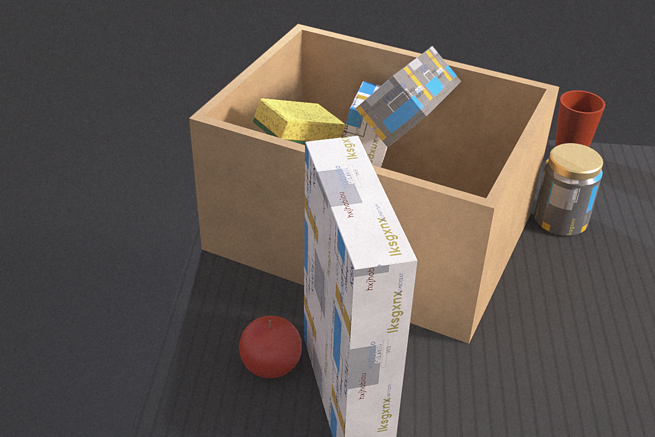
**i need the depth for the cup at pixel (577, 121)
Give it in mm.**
1314 mm

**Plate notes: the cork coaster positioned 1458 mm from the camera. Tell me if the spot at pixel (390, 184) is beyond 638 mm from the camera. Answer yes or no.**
yes

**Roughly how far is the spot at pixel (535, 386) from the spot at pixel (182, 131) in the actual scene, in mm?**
1762 mm

